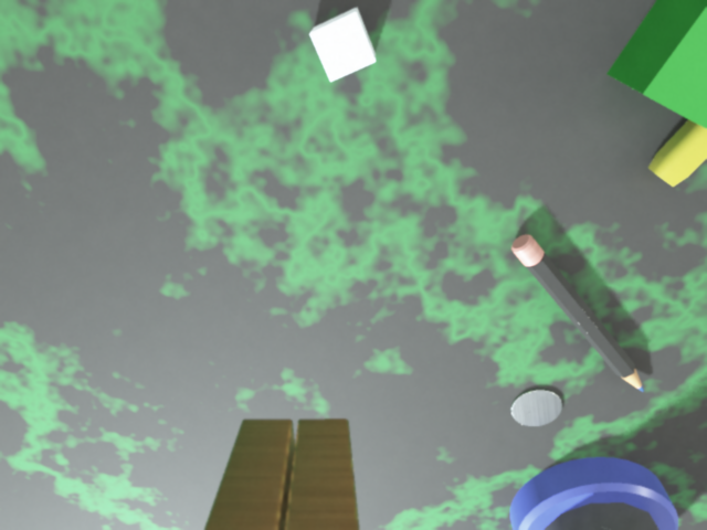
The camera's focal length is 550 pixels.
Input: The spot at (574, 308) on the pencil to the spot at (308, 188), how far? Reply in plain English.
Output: A straight line from the spot at (574, 308) on the pencil to the spot at (308, 188) would be 13 cm long.
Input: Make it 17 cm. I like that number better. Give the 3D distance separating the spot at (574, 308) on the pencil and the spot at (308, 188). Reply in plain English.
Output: The segment joining the spot at (574, 308) on the pencil and the spot at (308, 188) has a length of 13 cm.
